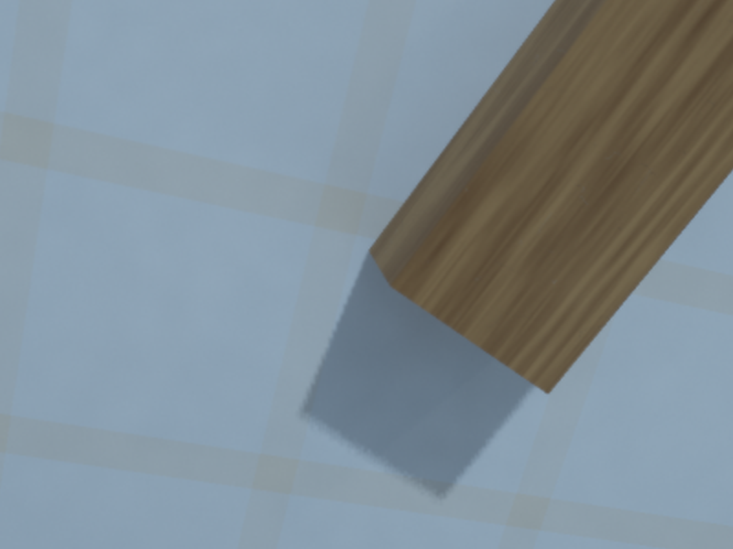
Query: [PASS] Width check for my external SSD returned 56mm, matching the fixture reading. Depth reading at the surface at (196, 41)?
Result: ~154mm.
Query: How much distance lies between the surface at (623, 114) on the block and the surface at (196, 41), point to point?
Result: ~72mm.
